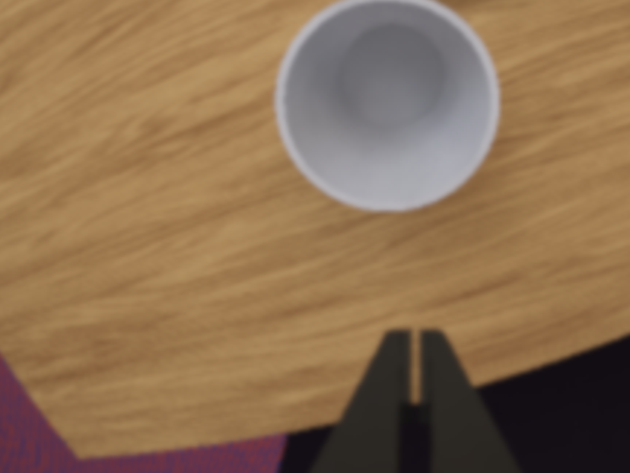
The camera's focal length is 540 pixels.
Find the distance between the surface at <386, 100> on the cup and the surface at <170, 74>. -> Approx. 11.8 cm.
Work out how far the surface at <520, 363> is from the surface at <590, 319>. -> Approx. 5.3 cm.
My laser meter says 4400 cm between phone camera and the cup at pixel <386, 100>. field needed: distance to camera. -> I think there's been a mix-up: it looks like 26.2 cm, not 4400 cm.
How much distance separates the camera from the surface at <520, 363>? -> Approx. 32.3 cm.
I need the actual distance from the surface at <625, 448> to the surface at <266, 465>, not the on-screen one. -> Approx. 144.5 cm.
